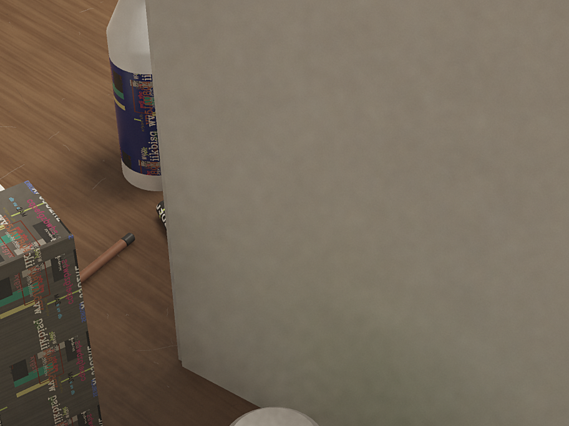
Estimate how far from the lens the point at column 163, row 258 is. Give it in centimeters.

99.1 cm

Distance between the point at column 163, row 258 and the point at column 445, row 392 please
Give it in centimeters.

29 cm

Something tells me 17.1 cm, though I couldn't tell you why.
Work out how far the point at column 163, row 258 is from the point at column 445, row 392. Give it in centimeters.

29 cm

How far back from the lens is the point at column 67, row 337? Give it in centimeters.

80.8 cm

